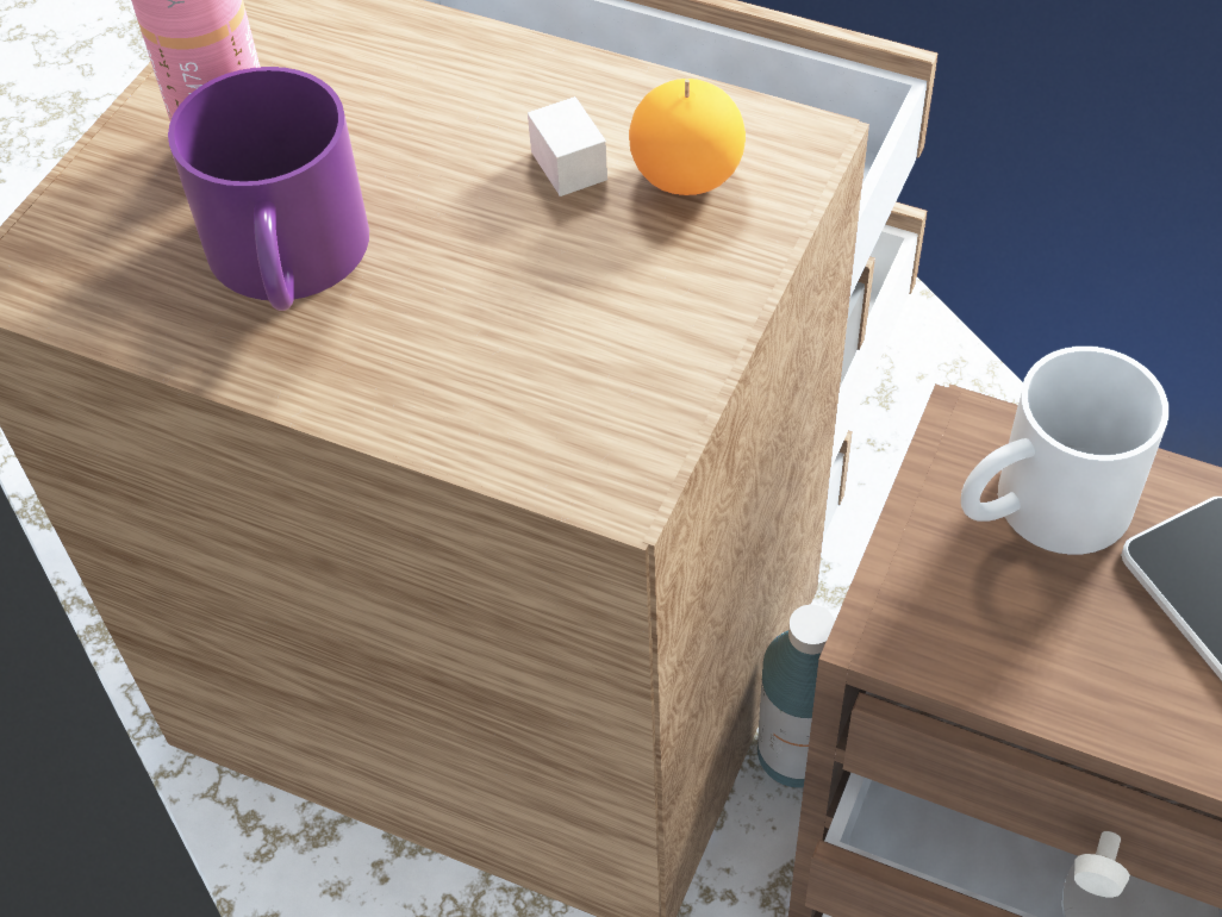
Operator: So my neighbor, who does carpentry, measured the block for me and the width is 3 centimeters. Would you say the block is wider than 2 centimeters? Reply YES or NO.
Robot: YES.
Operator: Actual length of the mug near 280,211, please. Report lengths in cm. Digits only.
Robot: 9
